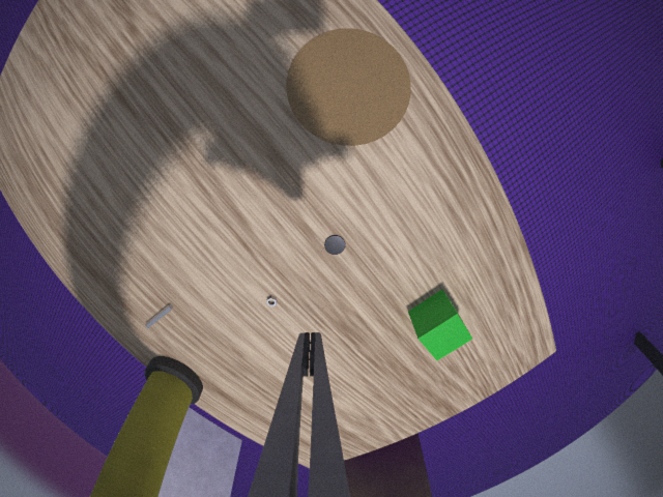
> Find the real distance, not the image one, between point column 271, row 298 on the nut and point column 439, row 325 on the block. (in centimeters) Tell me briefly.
My estimate is 16.8 cm.
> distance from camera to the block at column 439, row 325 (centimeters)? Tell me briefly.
Around 25.4 cm.
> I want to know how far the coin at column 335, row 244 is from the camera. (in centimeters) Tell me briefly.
The depth is 26.6 cm.
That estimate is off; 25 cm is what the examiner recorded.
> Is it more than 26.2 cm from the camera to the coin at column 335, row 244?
Nope.
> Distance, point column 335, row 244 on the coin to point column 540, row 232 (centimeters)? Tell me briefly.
I get 115.1 cm.
